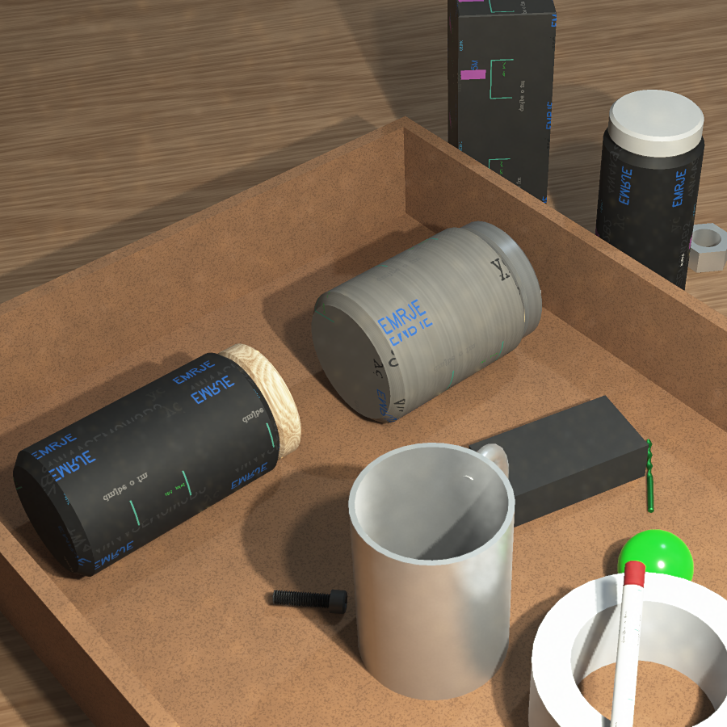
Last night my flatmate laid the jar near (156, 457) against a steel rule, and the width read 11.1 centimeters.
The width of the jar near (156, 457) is 11.1 centimeters.
